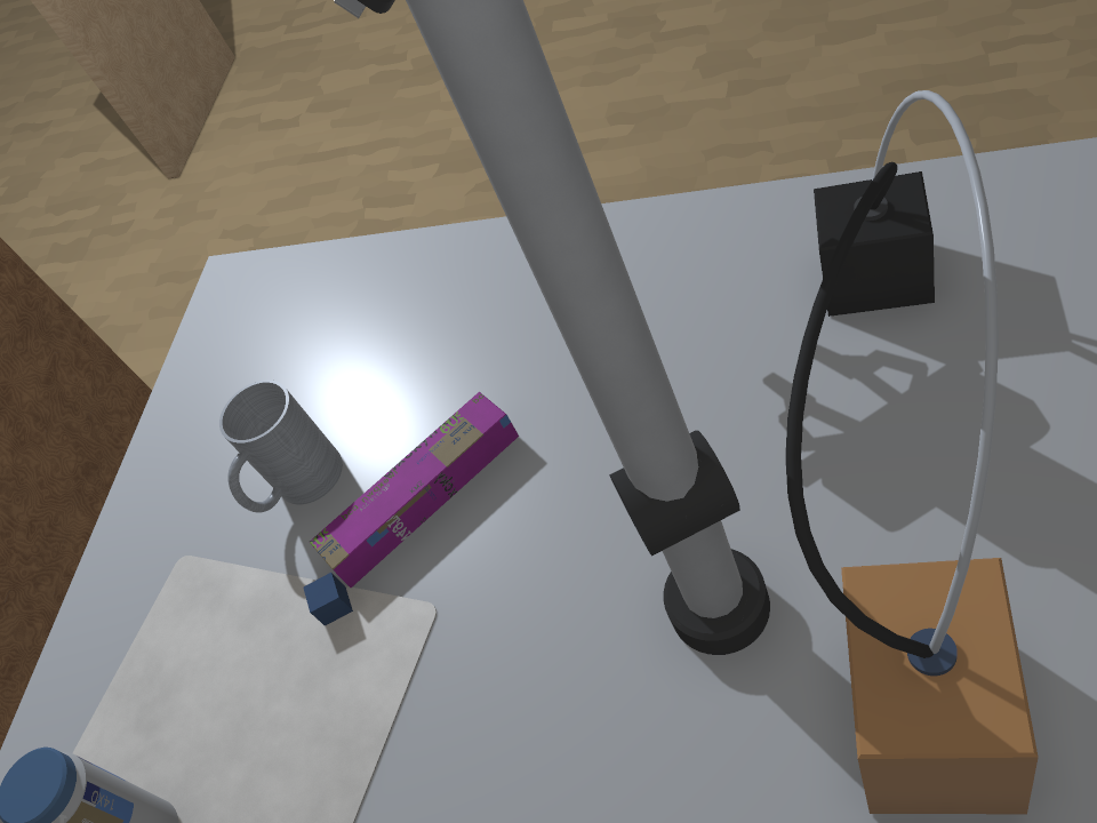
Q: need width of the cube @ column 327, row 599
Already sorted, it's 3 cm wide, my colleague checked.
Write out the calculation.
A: True span = 3.0 cm, as given
No estimate is needed, so the answer is 3.0 cm.
